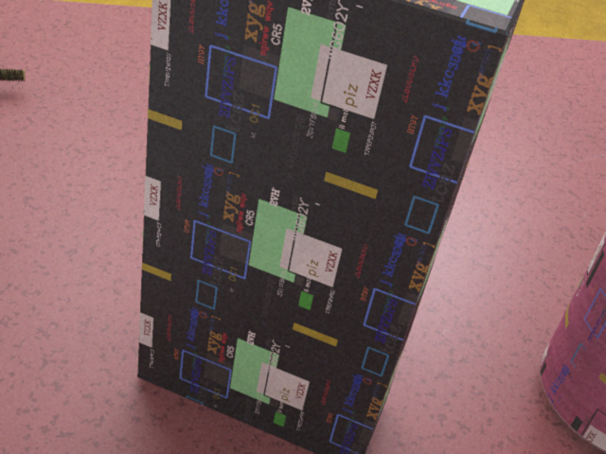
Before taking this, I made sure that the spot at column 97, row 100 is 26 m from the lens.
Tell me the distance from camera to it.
I think there's been a mix-up: it looks like 0.48 m, not 26 m.

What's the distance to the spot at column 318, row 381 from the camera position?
0.283 m

